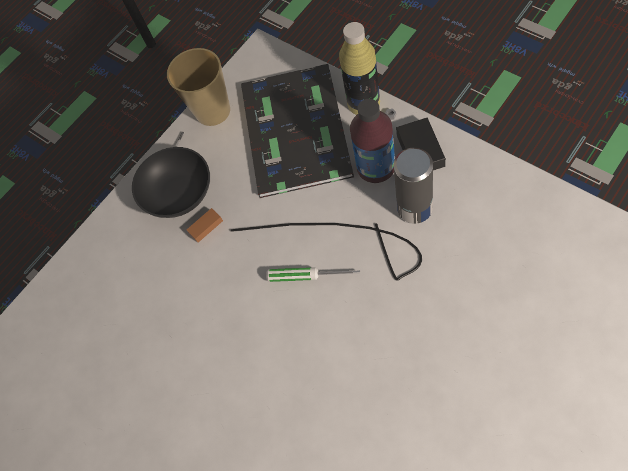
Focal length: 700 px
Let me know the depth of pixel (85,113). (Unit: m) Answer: 2.014 m
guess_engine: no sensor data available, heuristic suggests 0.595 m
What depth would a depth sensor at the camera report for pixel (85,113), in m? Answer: 2.014 m
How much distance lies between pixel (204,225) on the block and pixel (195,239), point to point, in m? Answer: 0.027 m
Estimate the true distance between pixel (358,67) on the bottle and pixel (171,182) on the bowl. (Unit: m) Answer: 0.353 m
